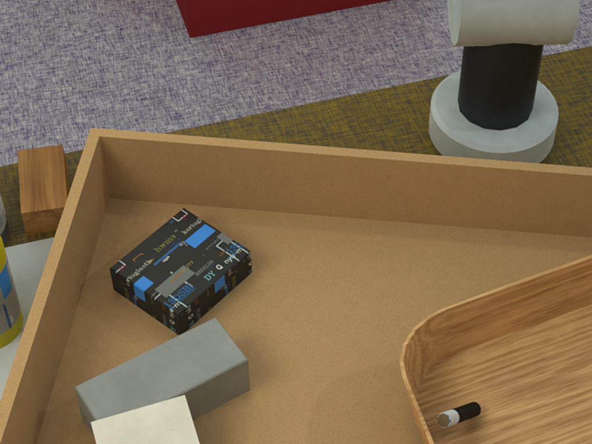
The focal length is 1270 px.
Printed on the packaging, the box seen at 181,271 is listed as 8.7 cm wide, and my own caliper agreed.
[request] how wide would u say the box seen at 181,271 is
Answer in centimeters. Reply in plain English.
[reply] I'll go with the given 8.7 cm.
